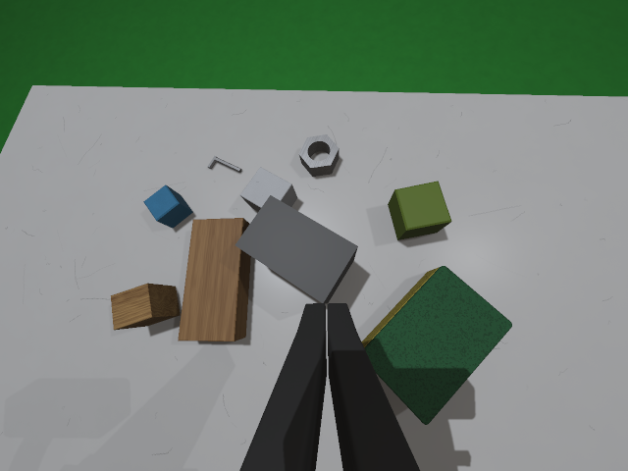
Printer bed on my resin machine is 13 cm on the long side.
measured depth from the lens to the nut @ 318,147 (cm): 30
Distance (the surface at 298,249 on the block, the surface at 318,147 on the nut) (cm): 15
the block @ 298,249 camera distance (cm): 20
